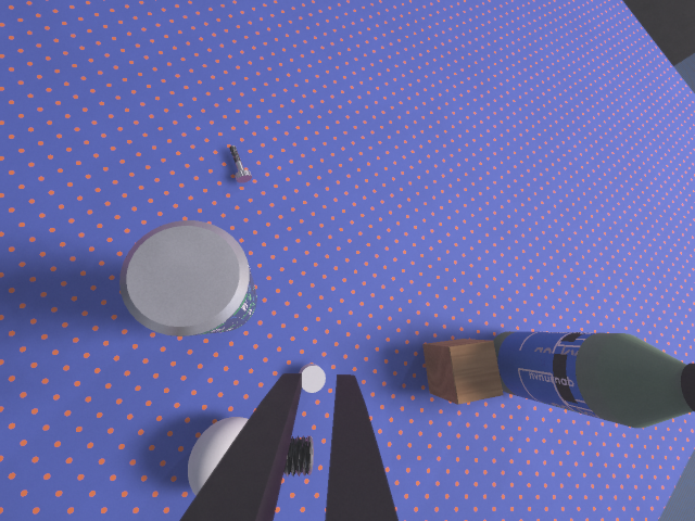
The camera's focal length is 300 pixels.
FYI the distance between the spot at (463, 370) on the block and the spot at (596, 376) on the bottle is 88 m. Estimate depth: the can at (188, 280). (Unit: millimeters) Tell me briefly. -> 132 millimetres, roughly.
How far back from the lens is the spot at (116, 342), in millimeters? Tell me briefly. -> 232 millimetres from the camera.
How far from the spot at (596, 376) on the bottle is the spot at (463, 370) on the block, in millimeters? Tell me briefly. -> It looks closer to 88 millimetres, so I'd double-check that 88 m.
